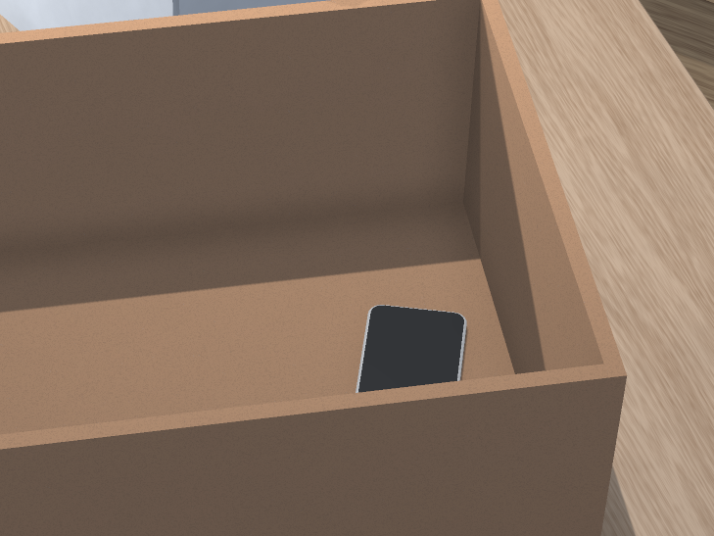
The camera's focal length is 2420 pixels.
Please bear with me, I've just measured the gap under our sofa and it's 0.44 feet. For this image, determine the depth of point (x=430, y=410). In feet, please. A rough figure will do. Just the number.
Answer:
5
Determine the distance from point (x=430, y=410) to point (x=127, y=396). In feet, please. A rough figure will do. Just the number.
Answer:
1
